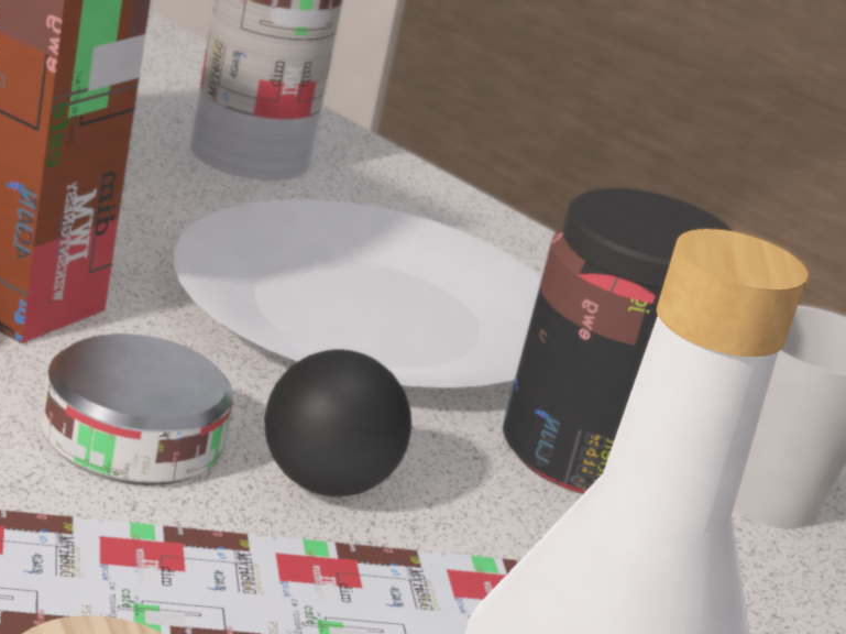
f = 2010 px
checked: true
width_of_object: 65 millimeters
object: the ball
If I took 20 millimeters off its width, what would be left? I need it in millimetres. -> 45
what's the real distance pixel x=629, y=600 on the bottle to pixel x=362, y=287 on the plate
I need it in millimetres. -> 645
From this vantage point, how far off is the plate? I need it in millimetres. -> 1107
